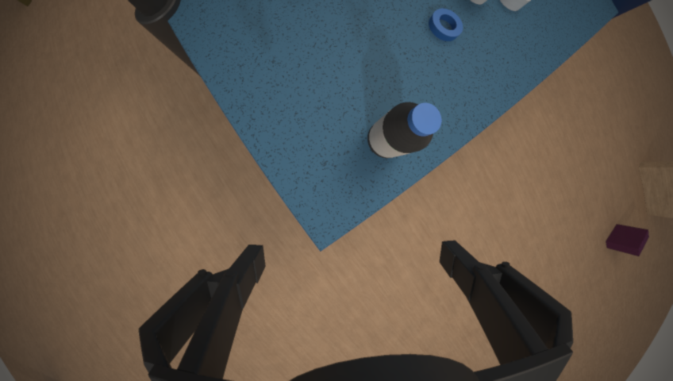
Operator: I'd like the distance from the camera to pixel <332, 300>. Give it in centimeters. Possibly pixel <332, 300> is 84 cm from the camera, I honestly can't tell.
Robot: 113.8 cm
